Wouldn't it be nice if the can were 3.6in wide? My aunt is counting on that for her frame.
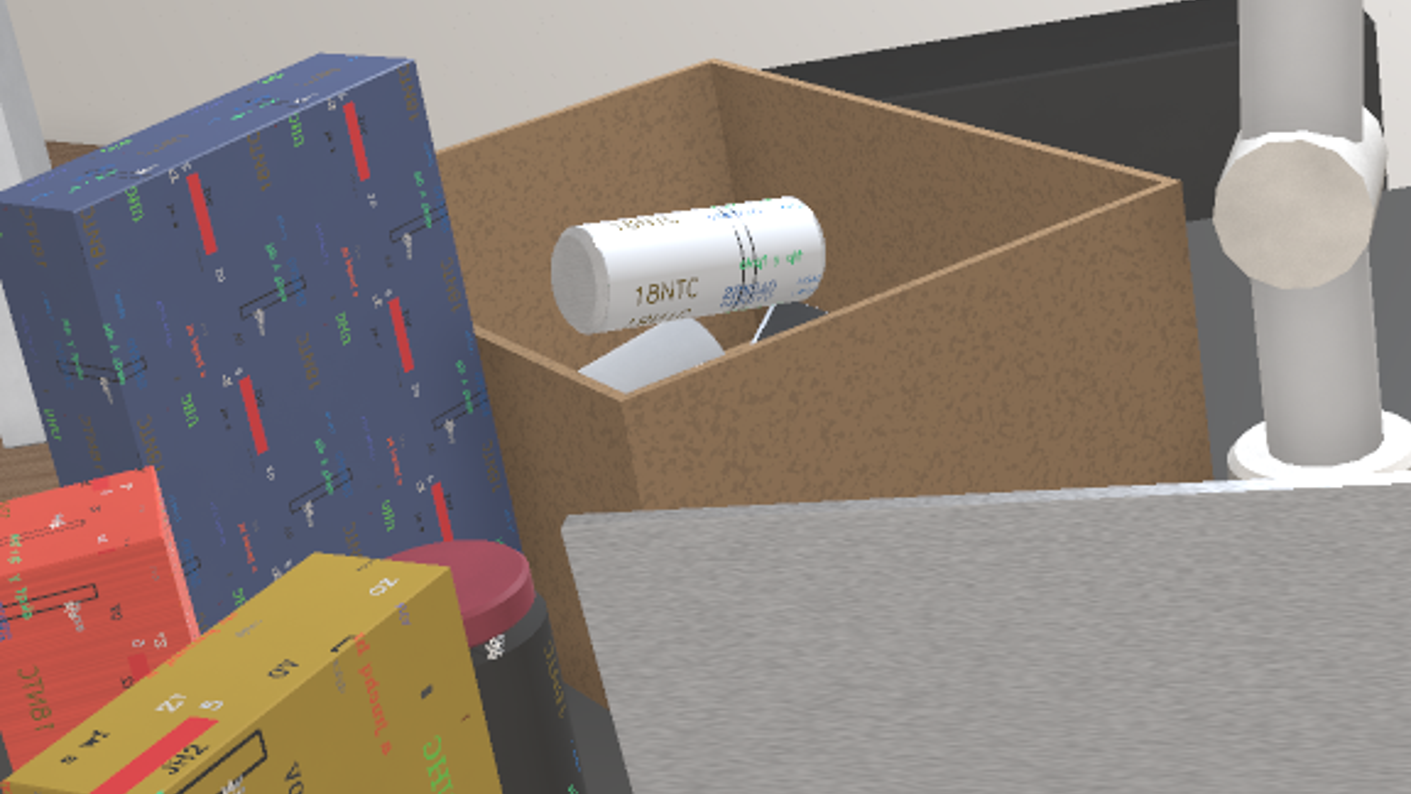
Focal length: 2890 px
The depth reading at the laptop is 36.5in.
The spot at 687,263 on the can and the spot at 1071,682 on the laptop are 21.1in apart.
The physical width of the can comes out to 2in.
